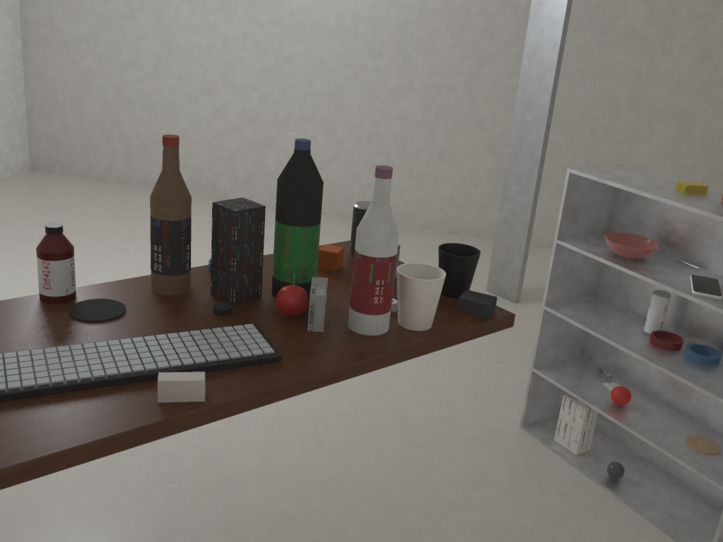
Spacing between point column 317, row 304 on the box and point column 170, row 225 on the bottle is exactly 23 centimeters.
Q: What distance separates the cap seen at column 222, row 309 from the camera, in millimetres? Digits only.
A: 995
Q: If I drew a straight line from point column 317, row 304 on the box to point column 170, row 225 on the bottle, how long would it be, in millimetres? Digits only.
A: 230
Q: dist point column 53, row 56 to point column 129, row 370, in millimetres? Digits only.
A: 3203
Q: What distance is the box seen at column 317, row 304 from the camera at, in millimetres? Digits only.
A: 961
